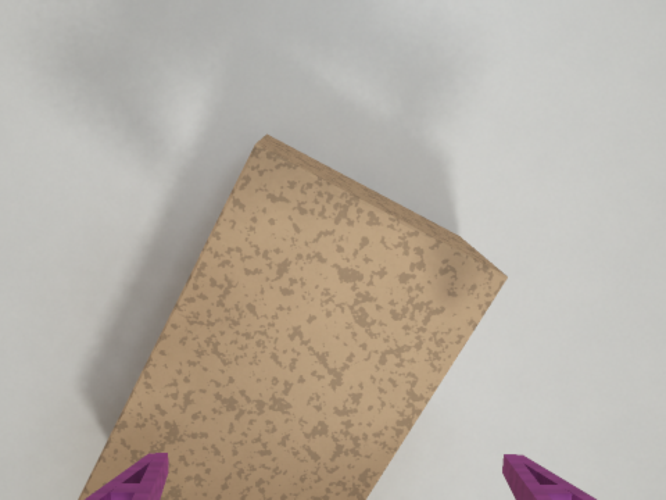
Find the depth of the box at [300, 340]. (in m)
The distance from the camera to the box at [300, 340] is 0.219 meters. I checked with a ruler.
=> 0.219 meters
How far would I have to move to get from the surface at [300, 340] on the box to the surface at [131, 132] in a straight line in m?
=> 0.127 meters
